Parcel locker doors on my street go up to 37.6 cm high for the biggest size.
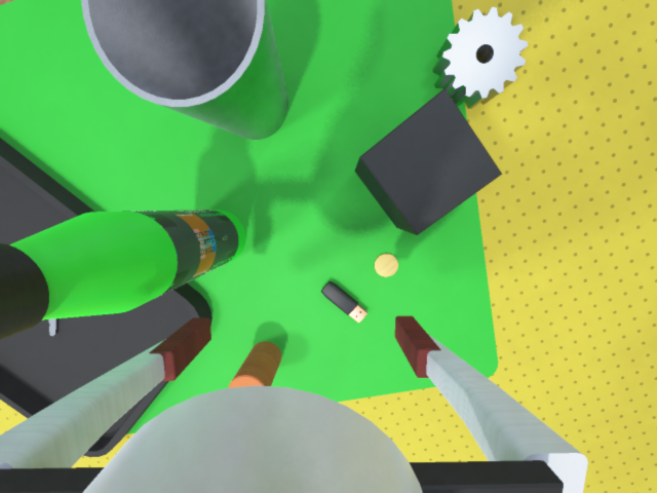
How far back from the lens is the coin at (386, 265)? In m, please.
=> ~0.21 metres
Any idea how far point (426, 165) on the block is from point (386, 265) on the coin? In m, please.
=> ~0.094 metres
